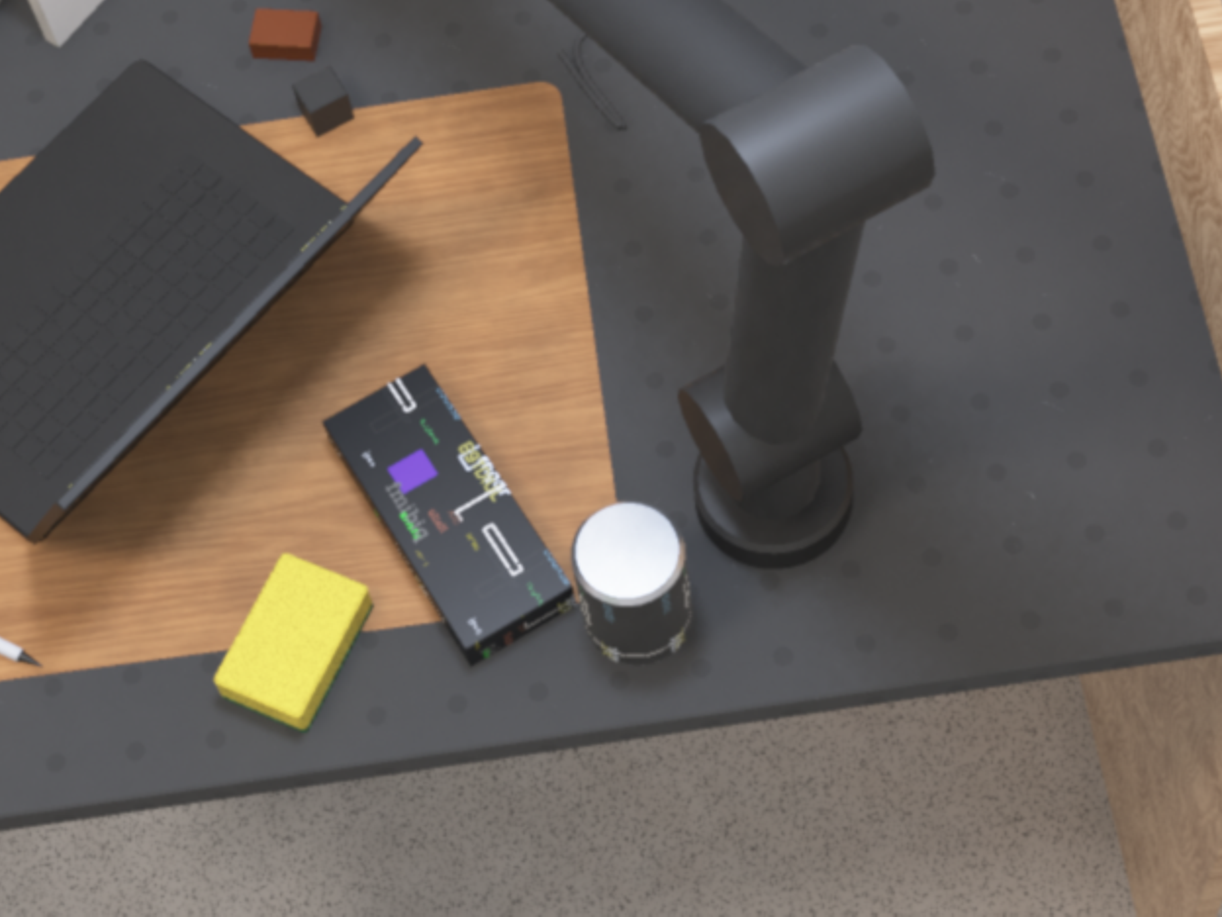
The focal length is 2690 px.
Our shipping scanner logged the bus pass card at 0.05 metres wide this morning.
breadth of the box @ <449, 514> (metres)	0.09
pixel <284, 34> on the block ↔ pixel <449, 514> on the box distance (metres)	0.44
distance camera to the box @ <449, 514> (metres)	1.85
